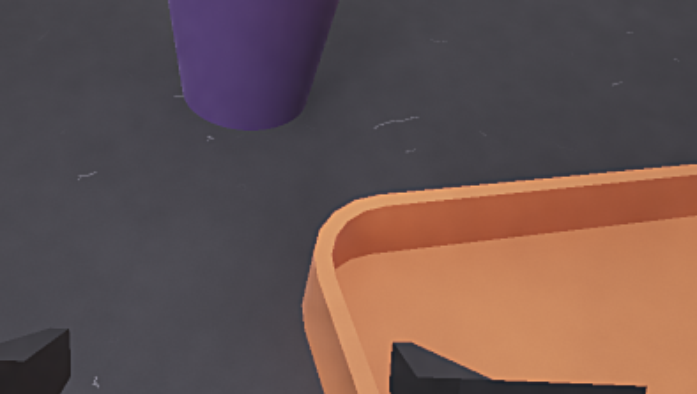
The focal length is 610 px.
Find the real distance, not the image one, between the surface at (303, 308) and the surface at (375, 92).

About 135 mm, straight-line.

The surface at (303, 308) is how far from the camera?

I'd estimate 198 mm.

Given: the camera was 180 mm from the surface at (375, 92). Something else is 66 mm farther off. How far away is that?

That comes to 246 mm.

